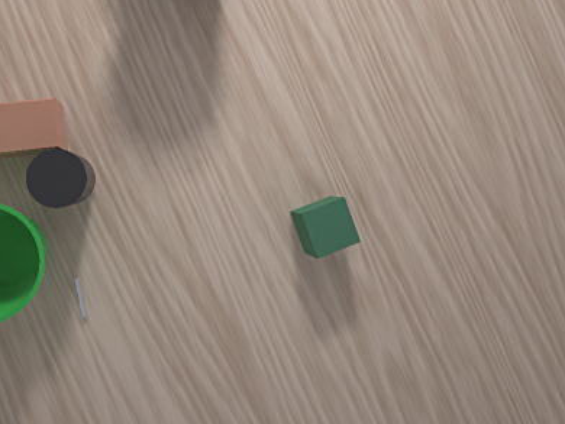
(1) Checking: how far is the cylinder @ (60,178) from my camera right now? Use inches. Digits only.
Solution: 14.1
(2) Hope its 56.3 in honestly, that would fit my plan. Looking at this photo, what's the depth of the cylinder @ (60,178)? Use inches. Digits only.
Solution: 14.1
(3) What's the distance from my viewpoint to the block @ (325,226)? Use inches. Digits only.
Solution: 17.1
